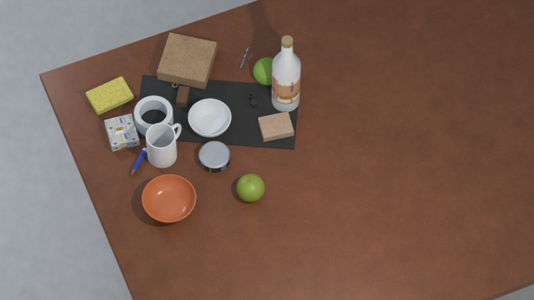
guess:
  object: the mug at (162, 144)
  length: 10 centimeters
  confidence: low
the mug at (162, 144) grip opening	8 centimeters
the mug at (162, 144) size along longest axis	12 centimeters
